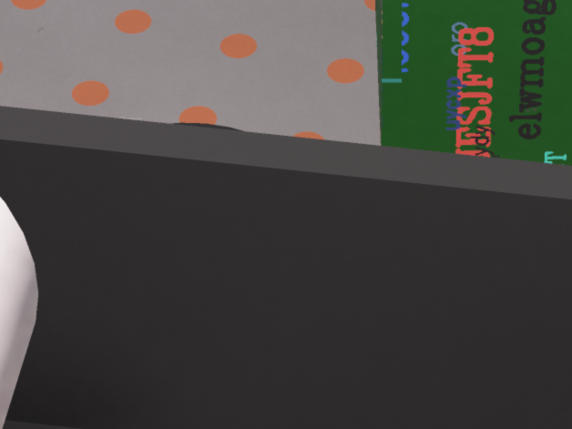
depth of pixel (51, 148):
63.1 cm.
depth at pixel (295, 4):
77 cm.
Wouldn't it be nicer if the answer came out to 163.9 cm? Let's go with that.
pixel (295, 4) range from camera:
77 cm.
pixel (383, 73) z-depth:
71.5 cm.
